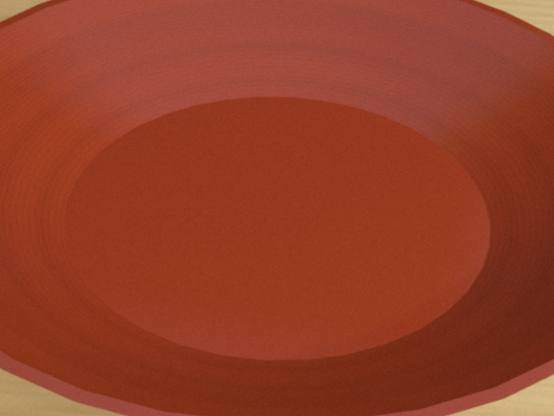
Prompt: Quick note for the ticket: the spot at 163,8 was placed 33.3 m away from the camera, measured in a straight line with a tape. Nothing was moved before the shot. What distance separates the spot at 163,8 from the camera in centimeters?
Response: It looks closer to 33.3 centimeters, so I'd double-check that 33.3 m.

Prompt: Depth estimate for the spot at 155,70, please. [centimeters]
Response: 32.5 centimeters

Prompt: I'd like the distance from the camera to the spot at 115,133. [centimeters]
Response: 31 centimeters

